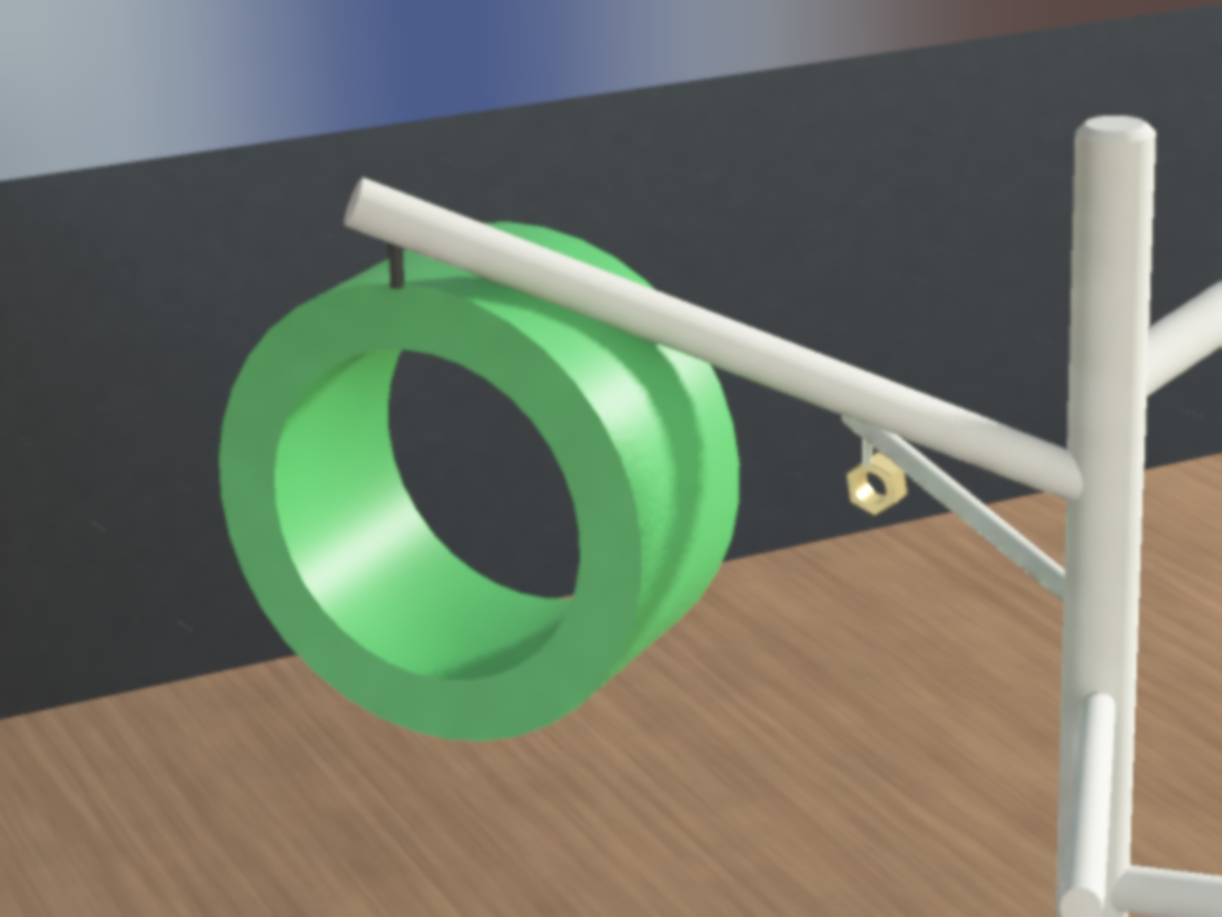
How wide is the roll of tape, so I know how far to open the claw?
About 11.2 cm across.

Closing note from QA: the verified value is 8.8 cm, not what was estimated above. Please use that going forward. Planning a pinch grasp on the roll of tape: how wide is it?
I'll go with the given 8.8 cm.

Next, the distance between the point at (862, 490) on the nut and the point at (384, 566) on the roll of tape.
I get 11.4 cm.

